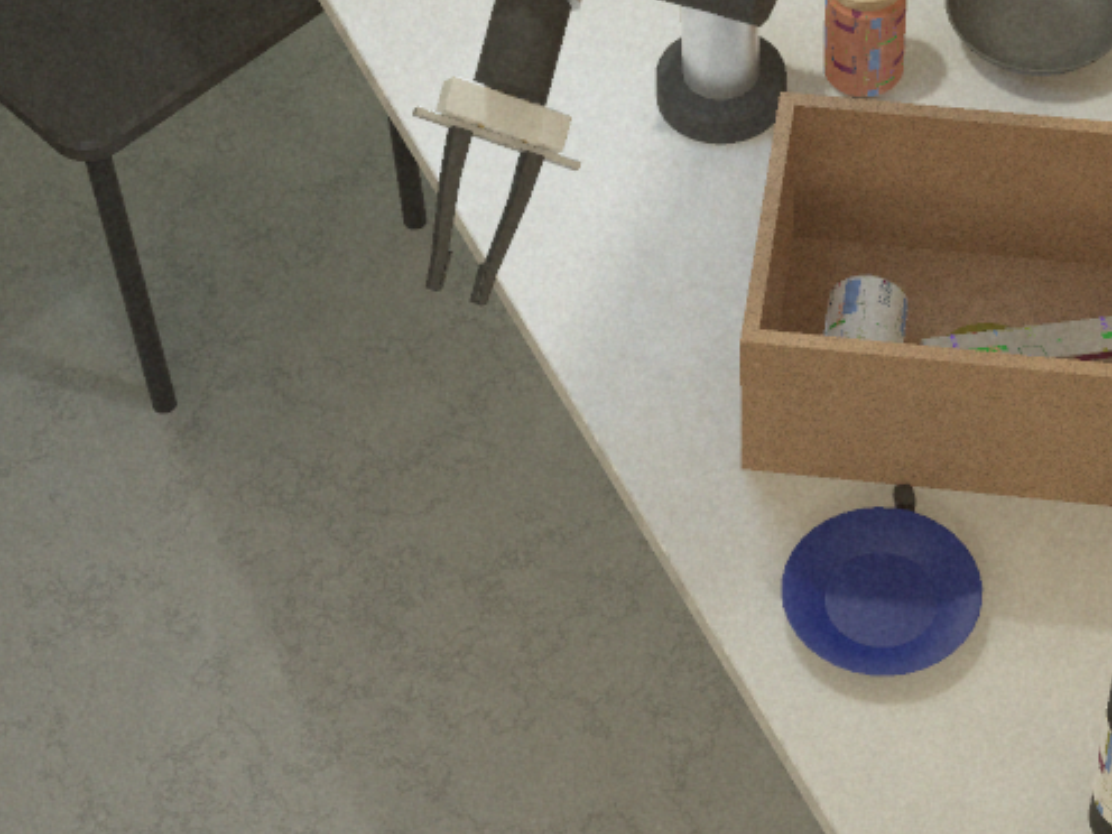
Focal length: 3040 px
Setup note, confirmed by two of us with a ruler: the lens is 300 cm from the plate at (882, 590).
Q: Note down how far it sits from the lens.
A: 300 cm from the camera.
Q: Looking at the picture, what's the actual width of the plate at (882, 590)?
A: 20 cm
